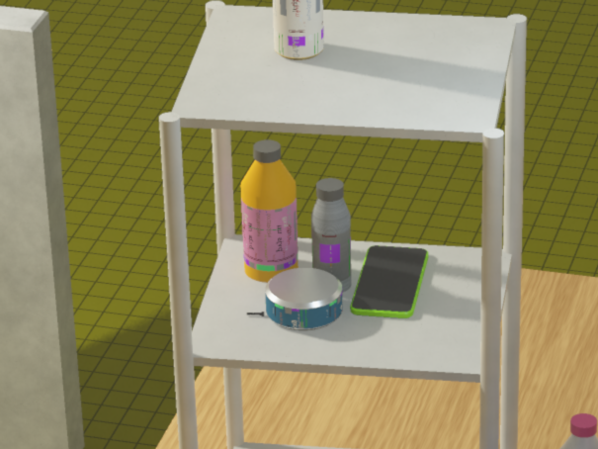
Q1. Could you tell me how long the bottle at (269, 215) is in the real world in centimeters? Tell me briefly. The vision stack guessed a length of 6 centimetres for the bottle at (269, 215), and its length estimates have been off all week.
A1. Somewhere around 16 cm.

